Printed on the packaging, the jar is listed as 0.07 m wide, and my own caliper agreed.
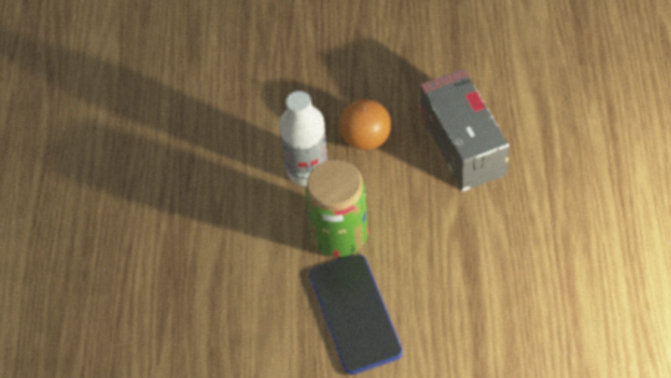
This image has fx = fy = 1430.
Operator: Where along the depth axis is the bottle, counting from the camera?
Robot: about 1.85 m
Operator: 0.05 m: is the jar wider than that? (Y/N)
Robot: Y
